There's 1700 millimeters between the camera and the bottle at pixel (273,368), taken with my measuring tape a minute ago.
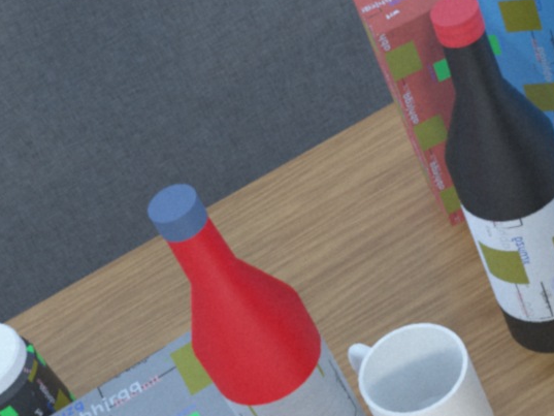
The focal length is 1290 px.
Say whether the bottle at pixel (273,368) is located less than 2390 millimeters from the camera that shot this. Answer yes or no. yes
